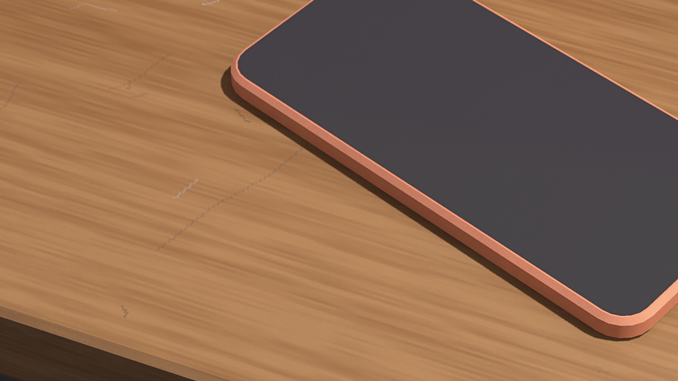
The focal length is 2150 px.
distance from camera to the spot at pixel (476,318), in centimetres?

About 56.2cm

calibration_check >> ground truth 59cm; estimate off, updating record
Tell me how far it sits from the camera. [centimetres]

59cm

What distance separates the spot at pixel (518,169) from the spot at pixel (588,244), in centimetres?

About 3.4cm

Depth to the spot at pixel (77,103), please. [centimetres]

About 65cm

